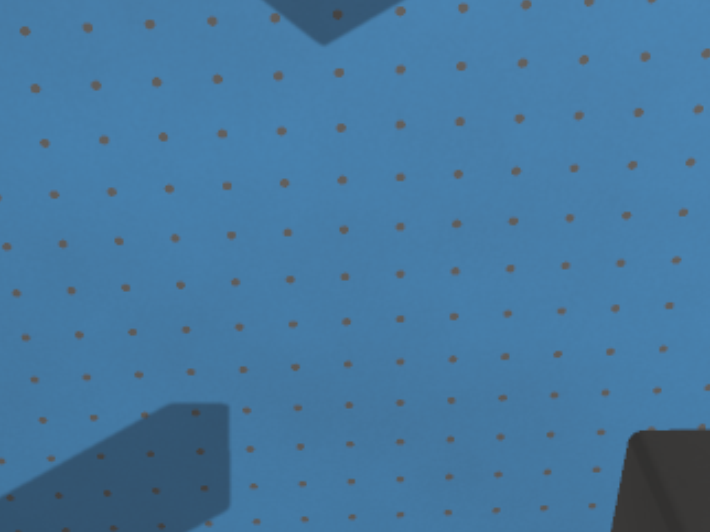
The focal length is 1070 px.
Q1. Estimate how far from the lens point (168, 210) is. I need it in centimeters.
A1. 15.1 cm

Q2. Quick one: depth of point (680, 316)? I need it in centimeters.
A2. 16.7 cm

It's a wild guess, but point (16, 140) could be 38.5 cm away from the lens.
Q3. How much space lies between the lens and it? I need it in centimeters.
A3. 14.3 cm

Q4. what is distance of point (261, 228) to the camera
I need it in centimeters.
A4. 15.3 cm

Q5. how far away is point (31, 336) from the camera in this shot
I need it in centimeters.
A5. 16.1 cm

